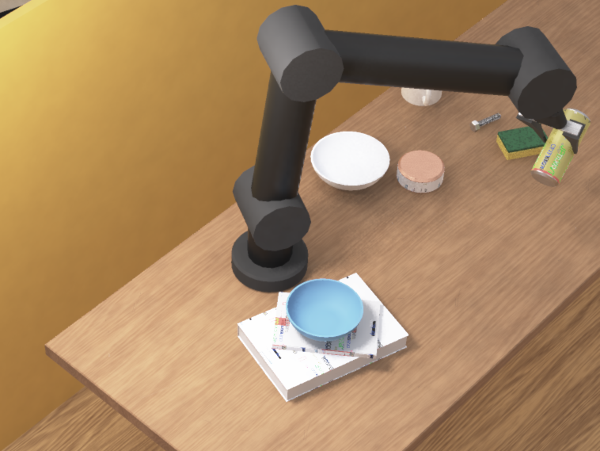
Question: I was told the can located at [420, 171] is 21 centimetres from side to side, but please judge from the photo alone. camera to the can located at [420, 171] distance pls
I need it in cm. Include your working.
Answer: Real size: about 8.4 cm
Edges: (397, 168), (443, 175)
Apparent size = sqrt((443 - 397)^2 + (175 - 168)^2) = 47 px
Focal length: about 1510 px
Distance from the camera = focal length * real size / apparent size = 1510 * 8.4 / 47 = 269.9 cm
